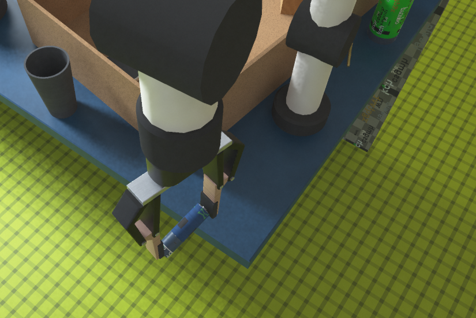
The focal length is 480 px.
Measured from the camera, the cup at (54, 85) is 74 cm away.
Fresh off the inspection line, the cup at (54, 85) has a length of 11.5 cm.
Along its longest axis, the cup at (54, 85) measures 11.5 cm.
